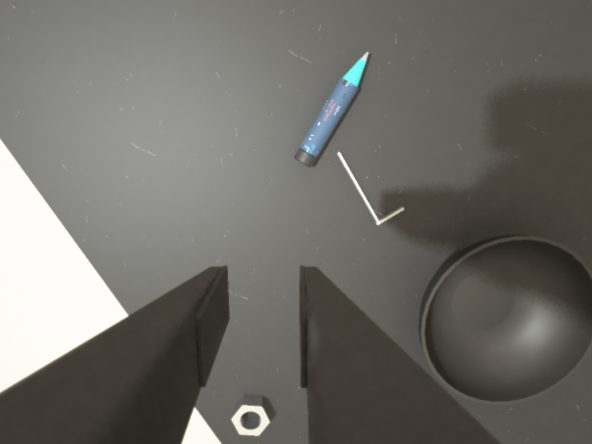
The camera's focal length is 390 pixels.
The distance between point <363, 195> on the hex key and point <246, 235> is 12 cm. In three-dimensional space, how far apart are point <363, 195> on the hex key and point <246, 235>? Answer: 12 cm
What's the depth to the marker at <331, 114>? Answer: 34.3 cm
